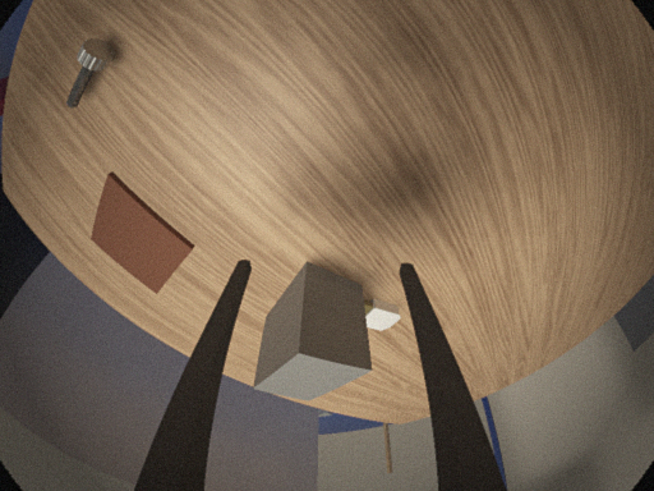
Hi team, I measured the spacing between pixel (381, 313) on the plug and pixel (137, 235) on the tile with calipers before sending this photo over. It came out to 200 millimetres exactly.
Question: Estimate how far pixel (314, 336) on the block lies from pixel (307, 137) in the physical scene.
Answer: 103 millimetres

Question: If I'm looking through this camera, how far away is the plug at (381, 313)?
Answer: 185 millimetres

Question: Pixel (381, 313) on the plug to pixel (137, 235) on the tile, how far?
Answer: 200 millimetres

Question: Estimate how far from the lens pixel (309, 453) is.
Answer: 662 millimetres

